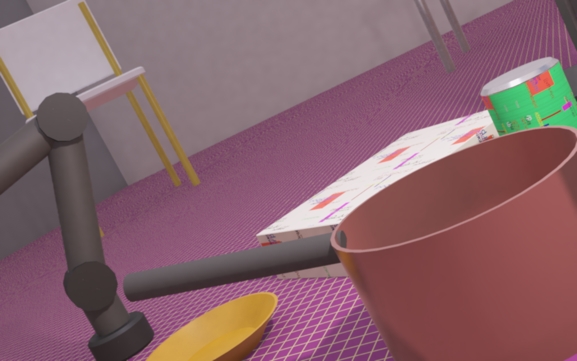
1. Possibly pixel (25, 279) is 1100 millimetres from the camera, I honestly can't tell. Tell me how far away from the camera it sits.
around 2158 millimetres
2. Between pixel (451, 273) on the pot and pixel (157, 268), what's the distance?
around 234 millimetres
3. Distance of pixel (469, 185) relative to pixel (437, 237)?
around 168 millimetres
